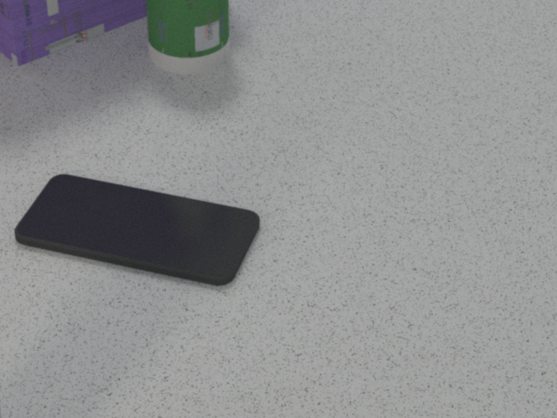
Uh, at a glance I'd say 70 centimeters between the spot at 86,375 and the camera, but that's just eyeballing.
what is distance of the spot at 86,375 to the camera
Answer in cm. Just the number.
79.4

